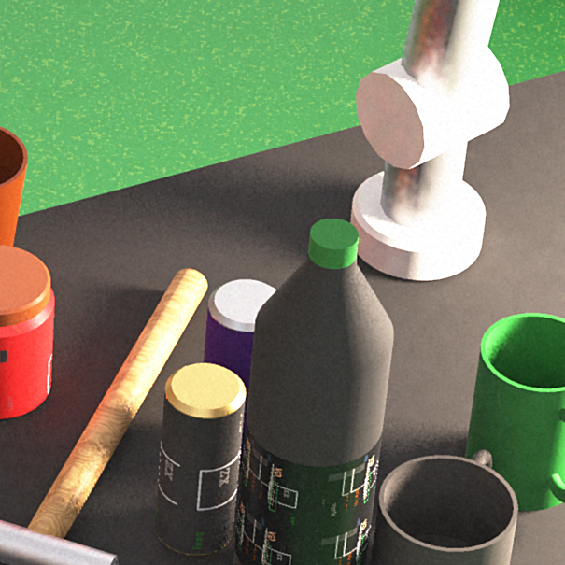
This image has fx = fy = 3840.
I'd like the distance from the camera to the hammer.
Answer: 2.62 m
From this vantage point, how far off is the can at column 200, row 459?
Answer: 2.53 m
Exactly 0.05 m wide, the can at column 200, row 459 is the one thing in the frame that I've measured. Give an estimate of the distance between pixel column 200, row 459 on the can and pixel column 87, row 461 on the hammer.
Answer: 0.11 m
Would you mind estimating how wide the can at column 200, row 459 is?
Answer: 0.05 m
